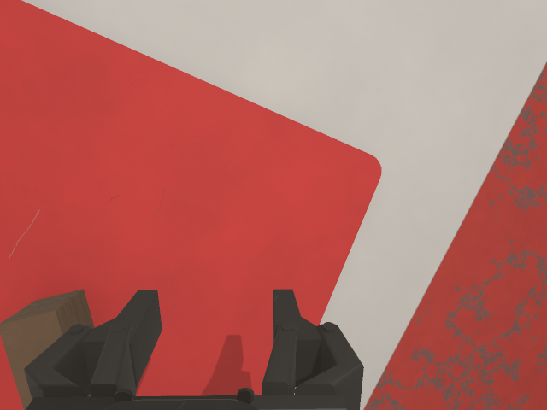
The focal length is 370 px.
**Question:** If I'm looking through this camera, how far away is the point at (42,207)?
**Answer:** about 22.9cm

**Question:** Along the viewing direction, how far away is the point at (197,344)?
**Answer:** about 24.8cm

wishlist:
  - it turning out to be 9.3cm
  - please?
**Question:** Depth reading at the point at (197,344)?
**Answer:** about 24.8cm

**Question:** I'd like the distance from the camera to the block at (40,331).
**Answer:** about 19.8cm

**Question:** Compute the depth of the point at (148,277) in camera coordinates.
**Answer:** about 24.1cm

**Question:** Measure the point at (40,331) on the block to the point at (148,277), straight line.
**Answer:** about 6.5cm

